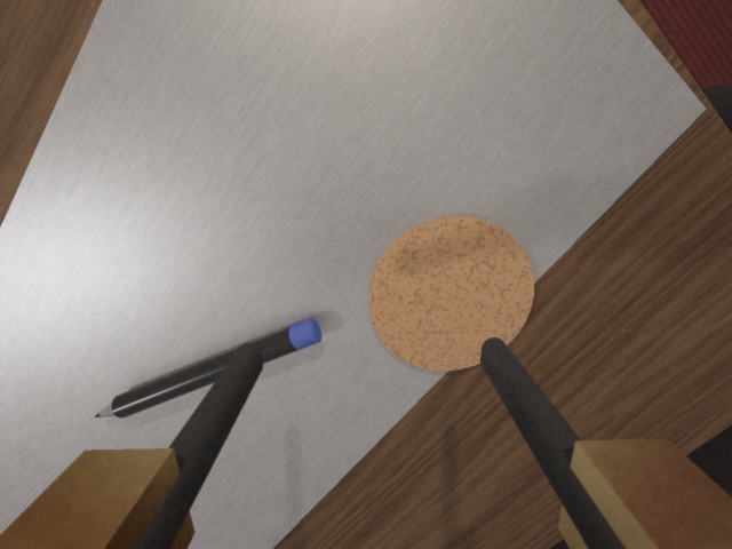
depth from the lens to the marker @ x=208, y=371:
7.2 in
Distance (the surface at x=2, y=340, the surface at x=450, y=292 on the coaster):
10 in
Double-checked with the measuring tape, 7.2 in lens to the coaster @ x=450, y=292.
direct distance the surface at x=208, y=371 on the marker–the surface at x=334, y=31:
7.1 in
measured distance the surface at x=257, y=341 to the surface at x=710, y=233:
10.1 in
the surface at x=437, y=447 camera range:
8.8 in
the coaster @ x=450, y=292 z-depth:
7.2 in
